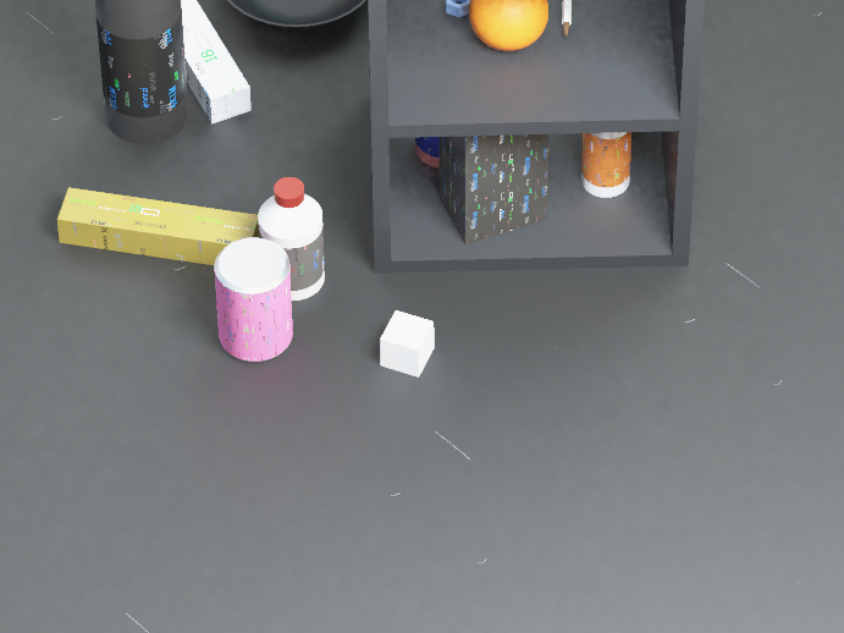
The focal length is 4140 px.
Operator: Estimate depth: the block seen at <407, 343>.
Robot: 4.07 m
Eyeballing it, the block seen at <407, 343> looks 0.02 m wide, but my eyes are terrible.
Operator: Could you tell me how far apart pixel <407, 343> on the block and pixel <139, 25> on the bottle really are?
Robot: 0.43 m
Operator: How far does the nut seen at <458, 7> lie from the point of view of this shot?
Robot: 4.12 m
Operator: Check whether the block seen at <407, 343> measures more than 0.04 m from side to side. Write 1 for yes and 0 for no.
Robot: 1
